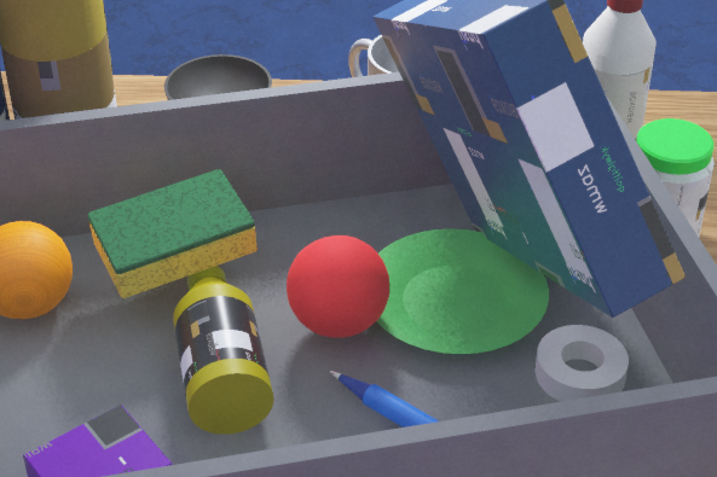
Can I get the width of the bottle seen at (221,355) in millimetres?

59

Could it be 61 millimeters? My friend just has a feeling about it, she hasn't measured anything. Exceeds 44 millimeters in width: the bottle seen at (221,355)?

Yes

